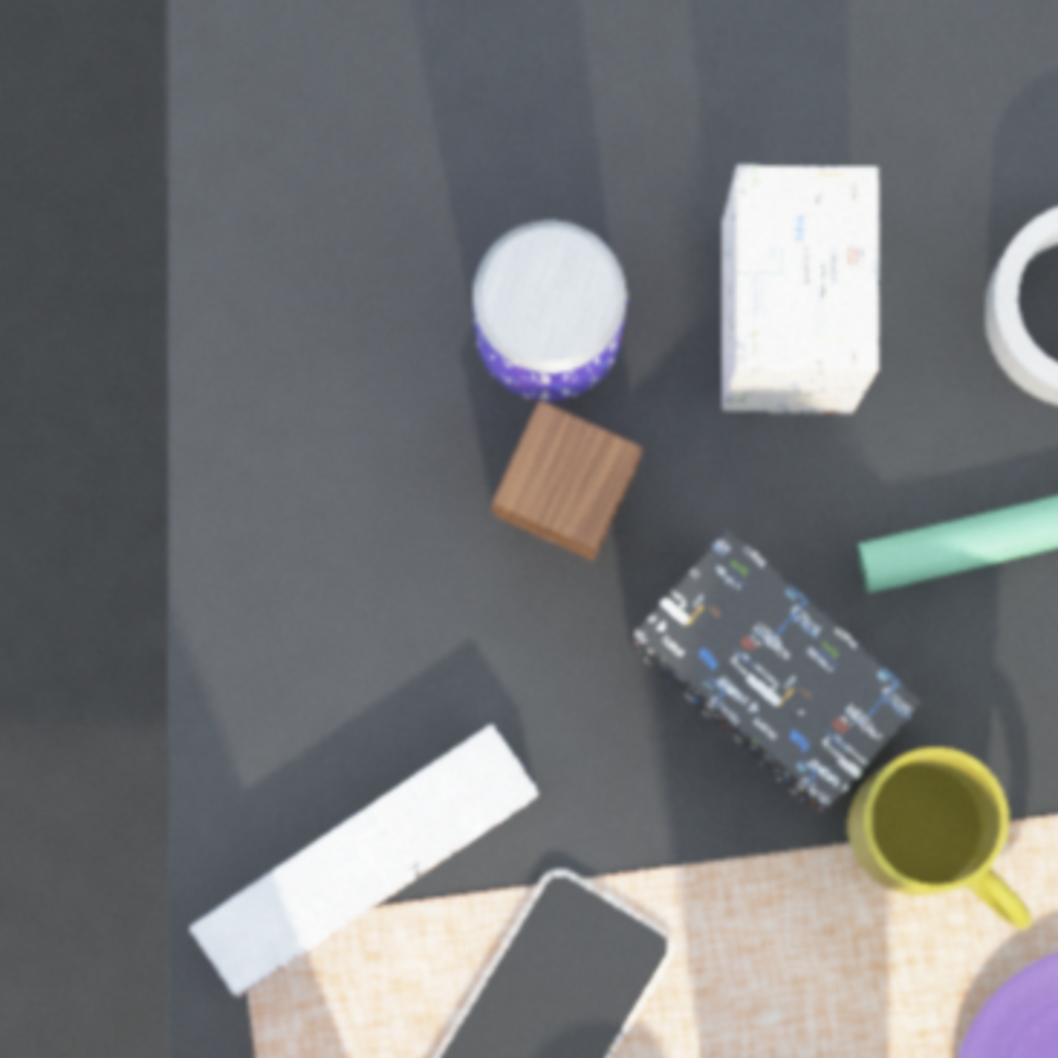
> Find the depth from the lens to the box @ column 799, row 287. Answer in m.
1.97 metres
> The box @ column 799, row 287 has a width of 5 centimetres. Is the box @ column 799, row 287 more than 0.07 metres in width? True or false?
false
